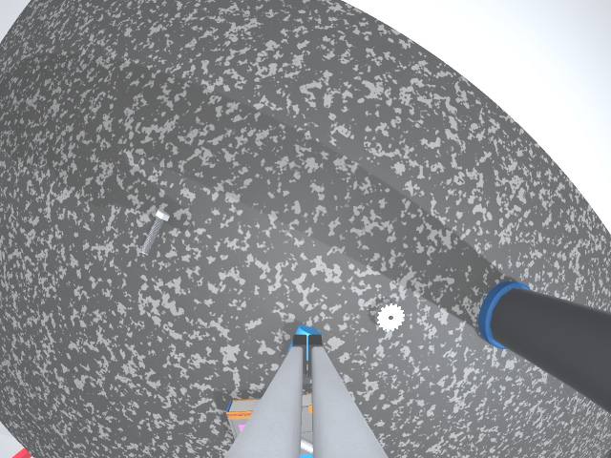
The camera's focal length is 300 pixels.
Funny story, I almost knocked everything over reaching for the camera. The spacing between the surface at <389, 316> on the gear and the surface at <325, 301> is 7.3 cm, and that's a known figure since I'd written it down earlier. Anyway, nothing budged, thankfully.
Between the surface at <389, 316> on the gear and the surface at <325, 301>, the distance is 7.3 cm.
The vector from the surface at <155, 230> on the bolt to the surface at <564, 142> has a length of 197.9 cm.
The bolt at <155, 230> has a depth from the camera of 31.3 cm.
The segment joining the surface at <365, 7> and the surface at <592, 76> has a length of 174.1 cm.
